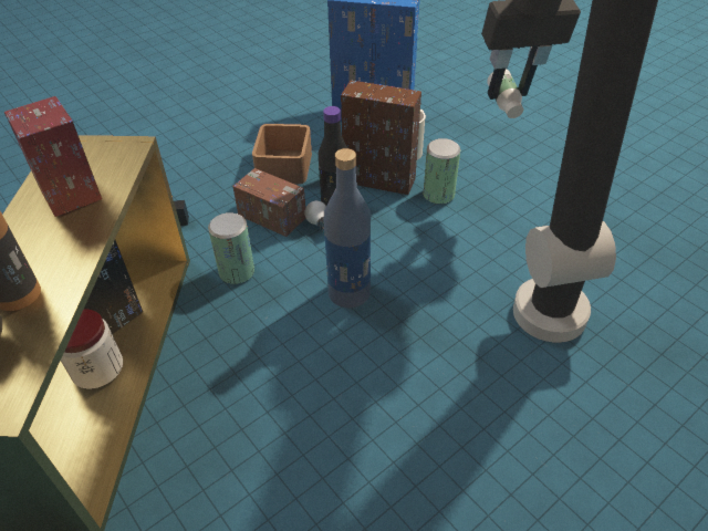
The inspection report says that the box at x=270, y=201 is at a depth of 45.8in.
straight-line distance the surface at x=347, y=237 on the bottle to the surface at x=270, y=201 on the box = 10.1in
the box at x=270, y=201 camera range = 45.8in
